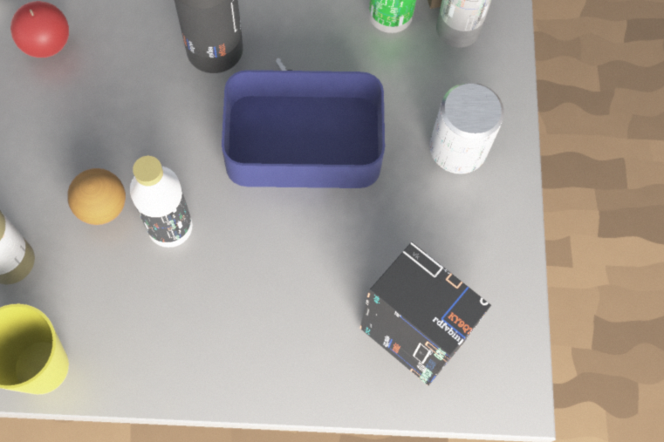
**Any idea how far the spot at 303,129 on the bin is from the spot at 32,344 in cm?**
42

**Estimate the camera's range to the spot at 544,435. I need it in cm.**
103.4

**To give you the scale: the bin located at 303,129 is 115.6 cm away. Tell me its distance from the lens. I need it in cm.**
115.6

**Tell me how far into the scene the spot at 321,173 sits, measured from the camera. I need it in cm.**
109.1

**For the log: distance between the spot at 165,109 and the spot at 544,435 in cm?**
61.2

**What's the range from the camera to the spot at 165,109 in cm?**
116.4

